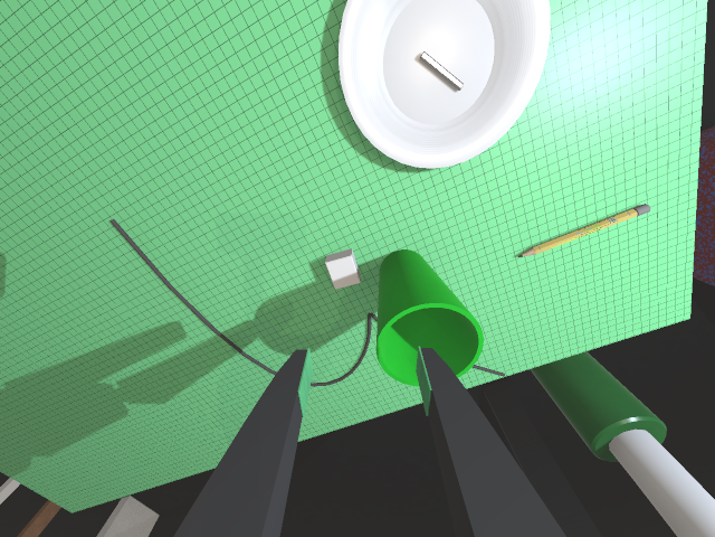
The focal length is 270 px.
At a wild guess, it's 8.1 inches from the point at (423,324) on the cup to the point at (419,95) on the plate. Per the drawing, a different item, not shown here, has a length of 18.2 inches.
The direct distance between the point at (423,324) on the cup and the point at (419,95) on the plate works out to 7 inches.
